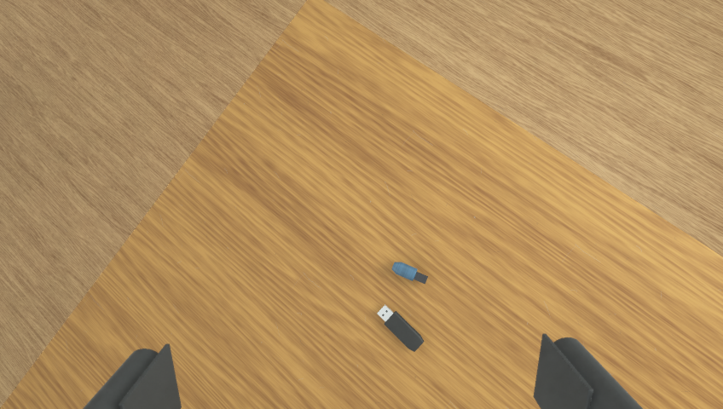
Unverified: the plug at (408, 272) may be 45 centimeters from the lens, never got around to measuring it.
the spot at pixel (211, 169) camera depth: 41.5 centimeters
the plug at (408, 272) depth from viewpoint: 34.7 centimeters
